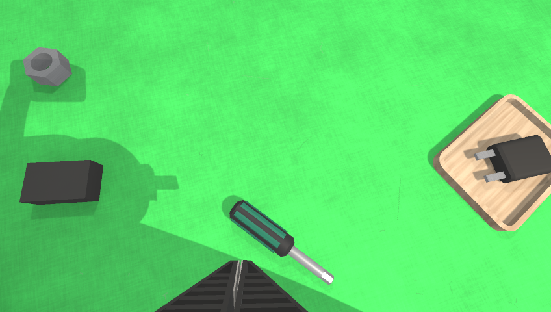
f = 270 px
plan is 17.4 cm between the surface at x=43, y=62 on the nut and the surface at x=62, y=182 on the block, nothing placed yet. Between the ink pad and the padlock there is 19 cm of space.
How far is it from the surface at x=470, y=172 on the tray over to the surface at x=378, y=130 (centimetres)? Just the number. 9.5
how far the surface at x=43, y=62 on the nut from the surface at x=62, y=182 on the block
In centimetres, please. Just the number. 13.9
